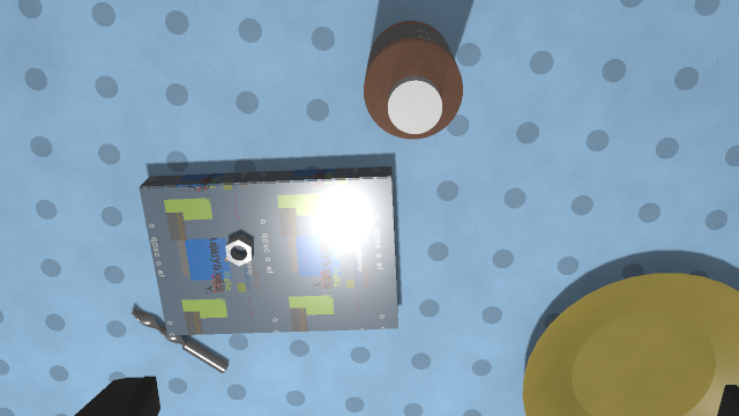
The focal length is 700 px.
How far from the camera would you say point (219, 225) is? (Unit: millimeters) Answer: About 531 mm
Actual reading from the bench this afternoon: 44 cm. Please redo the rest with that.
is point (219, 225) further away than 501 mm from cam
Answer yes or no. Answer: No
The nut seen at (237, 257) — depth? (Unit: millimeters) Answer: About 443 mm
